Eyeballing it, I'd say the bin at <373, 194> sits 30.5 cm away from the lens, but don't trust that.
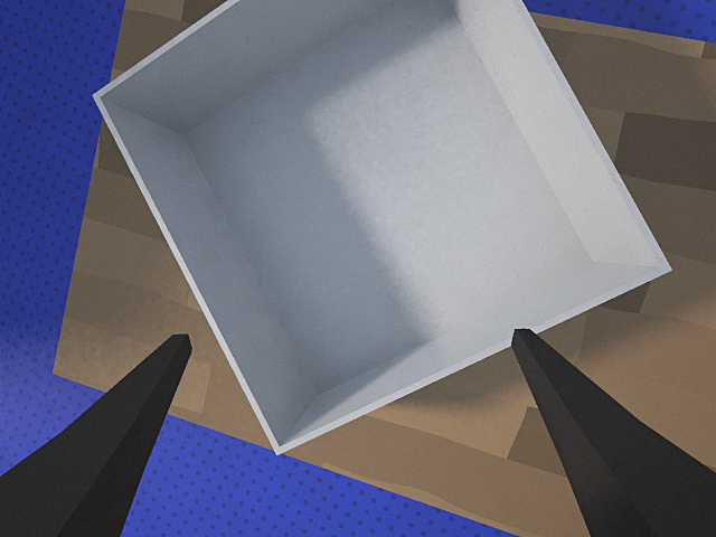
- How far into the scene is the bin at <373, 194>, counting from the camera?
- 28.4 cm
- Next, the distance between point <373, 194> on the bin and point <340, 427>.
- 16.5 cm
